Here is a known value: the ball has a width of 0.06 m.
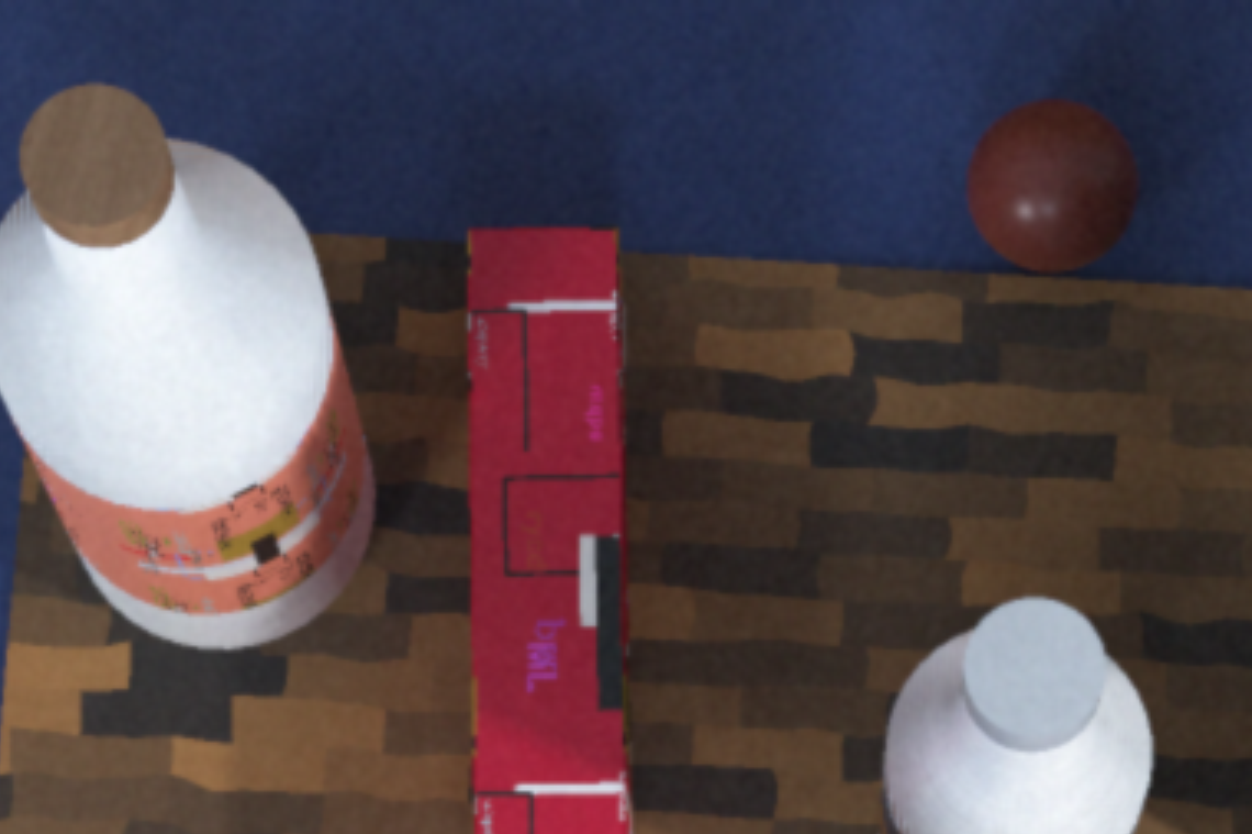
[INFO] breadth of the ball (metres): 0.06
